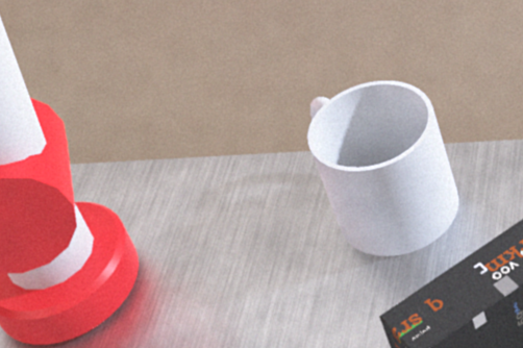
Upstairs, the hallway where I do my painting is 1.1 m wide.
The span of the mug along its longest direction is 0.119 m.
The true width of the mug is 0.083 m.
